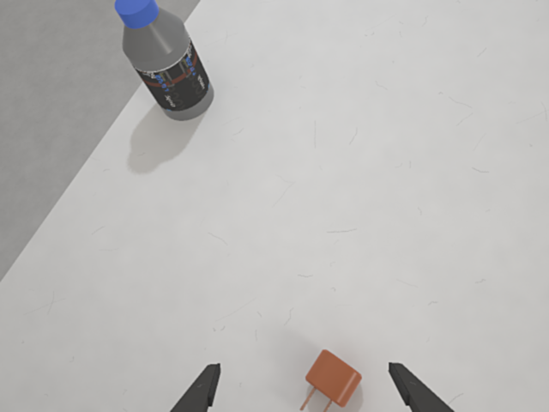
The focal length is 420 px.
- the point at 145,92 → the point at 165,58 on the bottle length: 105 mm
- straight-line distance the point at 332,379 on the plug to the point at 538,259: 167 mm
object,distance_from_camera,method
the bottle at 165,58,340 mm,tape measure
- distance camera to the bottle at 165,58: 340 mm
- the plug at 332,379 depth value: 266 mm
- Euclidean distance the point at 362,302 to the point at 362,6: 301 mm
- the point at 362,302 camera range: 305 mm
